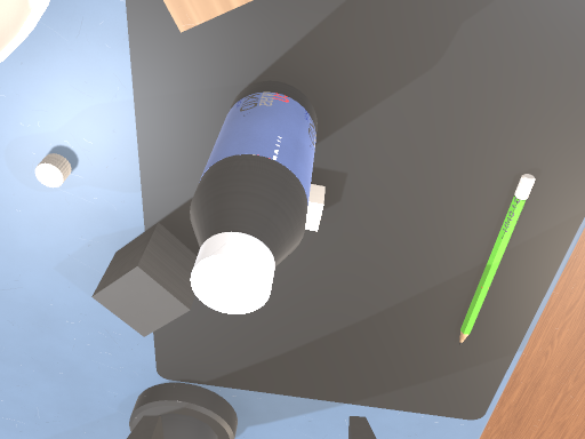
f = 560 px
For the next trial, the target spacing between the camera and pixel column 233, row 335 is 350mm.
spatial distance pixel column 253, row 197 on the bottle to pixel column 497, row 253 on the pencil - 191mm
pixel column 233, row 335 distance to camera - 419mm
